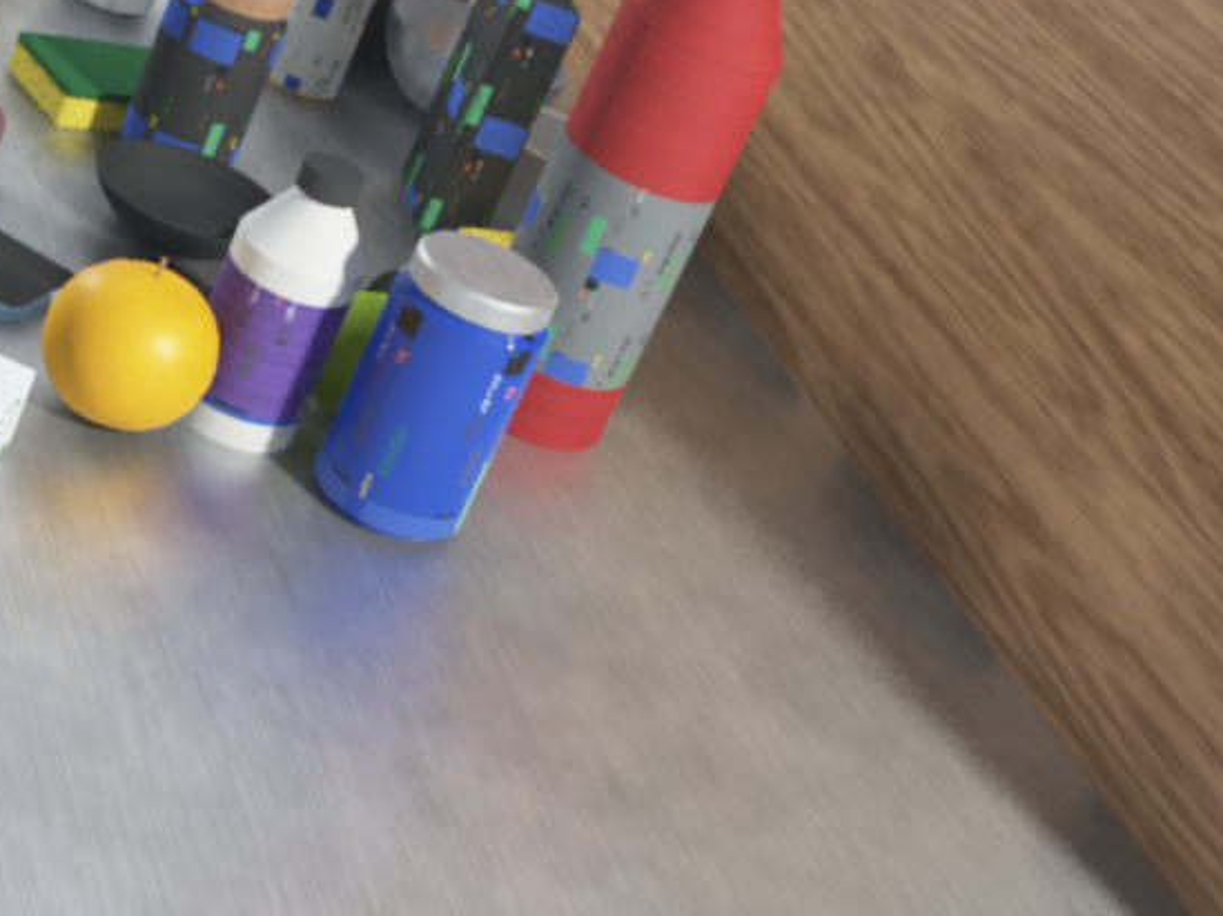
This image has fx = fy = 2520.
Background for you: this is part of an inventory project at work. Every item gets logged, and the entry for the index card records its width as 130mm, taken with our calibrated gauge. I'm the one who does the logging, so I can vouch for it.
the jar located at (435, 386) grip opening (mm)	73
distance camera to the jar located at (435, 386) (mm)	1146
